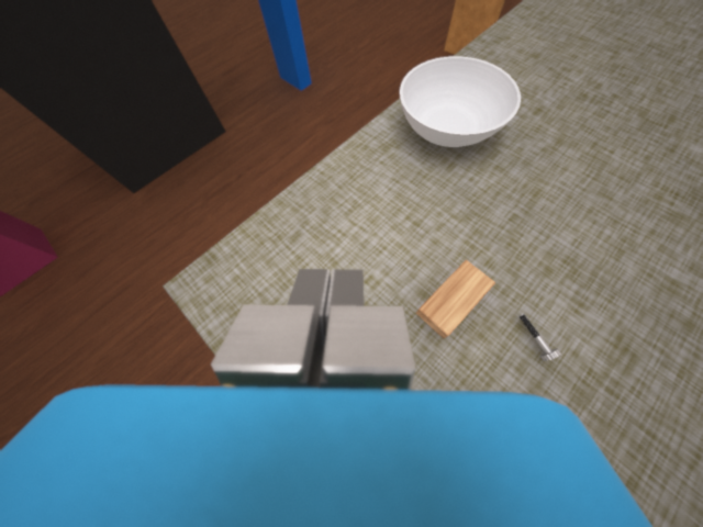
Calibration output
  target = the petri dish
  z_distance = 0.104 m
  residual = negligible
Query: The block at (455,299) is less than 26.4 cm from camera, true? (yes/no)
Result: Yes
